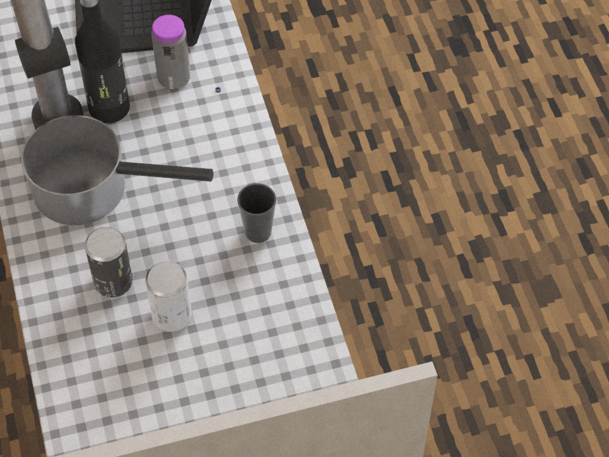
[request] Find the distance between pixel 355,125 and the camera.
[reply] Approximately 3.38 m
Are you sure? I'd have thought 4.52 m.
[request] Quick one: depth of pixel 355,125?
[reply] Approximately 3.38 m
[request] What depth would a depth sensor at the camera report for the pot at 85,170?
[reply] Approximately 2.46 m
